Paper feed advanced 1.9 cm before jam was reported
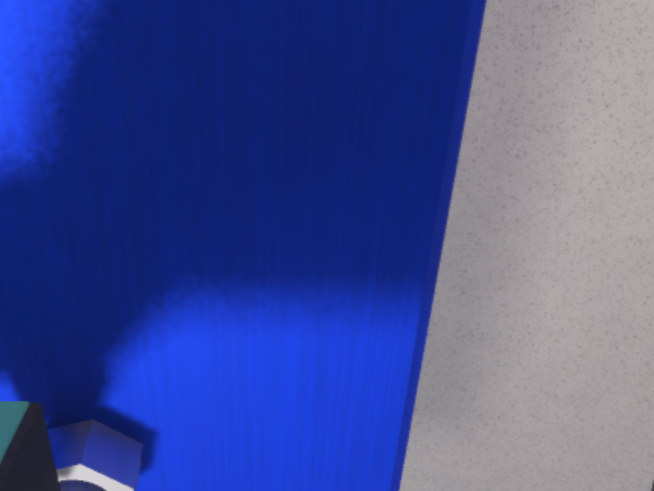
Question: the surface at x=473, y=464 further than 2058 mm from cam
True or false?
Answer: false

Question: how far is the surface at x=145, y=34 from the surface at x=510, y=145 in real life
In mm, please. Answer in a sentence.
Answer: In the real scene, the surface at x=510, y=145 and the surface at x=145, y=34 are separated by 1095 mm, point to point.

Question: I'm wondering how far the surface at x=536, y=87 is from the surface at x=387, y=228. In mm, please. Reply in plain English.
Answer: Straight-line distance, the surface at x=387, y=228 to the surface at x=536, y=87: 1035 mm.

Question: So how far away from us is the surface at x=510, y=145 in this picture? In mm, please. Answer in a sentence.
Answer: In camera coordinates, the surface at x=510, y=145 has a depth of 1148 mm.

